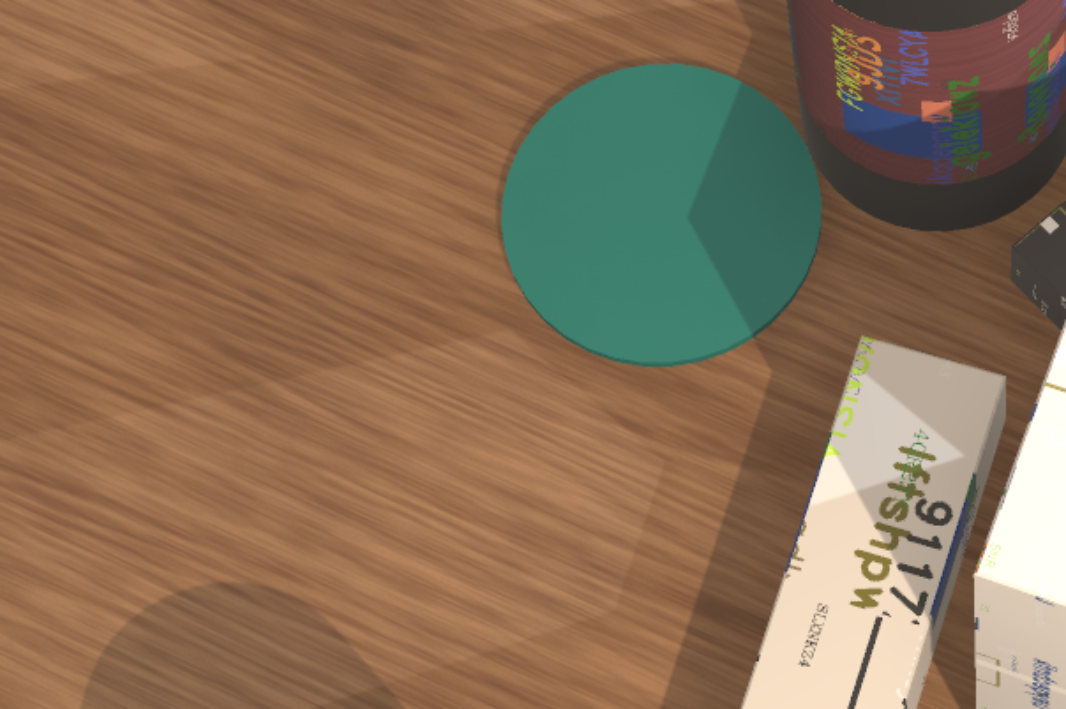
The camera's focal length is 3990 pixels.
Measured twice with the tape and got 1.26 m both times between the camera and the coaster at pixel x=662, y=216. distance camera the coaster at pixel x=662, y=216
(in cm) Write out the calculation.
Depth ≈ 126.0 cm (as stated)
Answer: 126.0 cm
